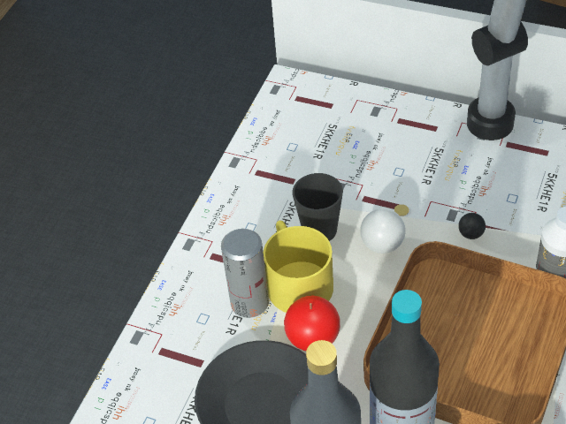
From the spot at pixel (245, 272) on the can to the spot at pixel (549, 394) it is 0.4 metres.
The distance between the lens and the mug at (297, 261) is 1.5 metres.
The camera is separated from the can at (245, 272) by 1.4 metres.
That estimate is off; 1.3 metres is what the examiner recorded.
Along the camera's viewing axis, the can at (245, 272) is 1.3 metres out.
